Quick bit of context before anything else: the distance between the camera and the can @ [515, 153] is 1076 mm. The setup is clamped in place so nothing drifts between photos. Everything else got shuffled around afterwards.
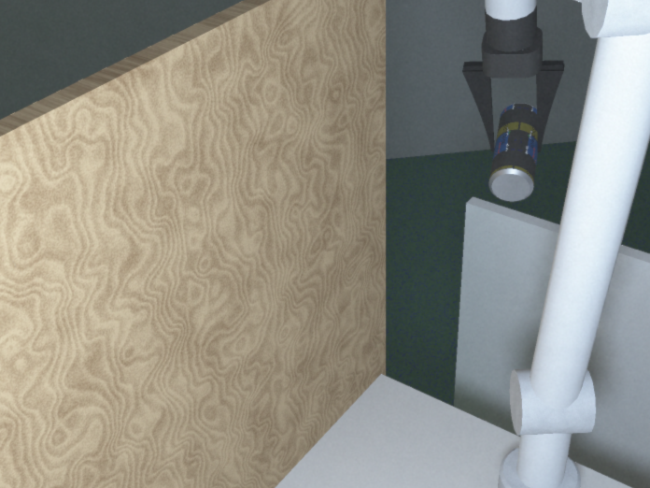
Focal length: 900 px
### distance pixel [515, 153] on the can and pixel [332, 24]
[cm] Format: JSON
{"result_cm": 31.6}

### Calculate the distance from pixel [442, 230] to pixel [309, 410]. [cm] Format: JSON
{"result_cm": 212.4}

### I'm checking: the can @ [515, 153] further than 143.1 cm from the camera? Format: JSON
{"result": false}

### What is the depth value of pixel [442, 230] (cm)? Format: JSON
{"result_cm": 315.7}

